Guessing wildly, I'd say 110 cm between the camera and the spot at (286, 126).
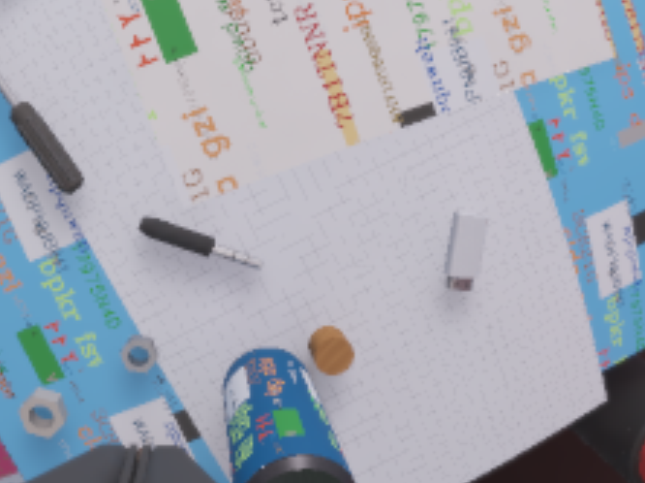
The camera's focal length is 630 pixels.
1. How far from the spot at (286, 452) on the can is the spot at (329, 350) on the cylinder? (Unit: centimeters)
11.2
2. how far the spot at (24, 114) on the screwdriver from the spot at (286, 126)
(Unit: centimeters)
14.3
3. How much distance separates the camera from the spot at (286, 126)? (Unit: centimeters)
34.6
